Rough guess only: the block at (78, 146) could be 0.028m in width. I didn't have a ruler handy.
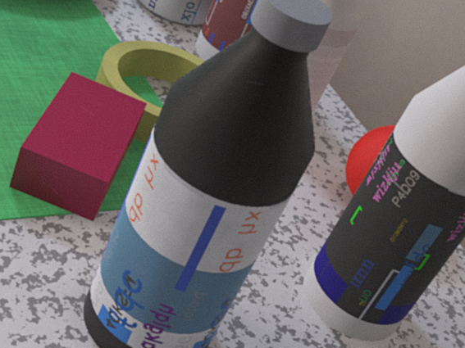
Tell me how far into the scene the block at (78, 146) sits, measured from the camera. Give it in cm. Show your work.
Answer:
Physical size: about 5.4 cm
Edges: (34, 126), (121, 163)
Size in the image = sqrt((121 - 34)^2 + (163 - 126)^2) = 95 px
Focal length: about 870 px
Distance = focal length * physical size / size in the image = 870 * 5.4 / 95 = 49.5 cm
